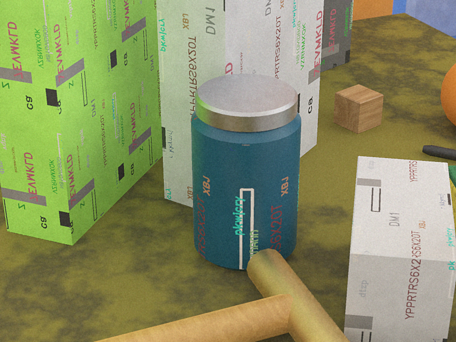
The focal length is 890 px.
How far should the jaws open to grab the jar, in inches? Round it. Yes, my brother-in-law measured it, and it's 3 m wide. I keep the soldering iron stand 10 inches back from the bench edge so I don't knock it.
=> 3 m can't be right. It looks like about 3 inches.
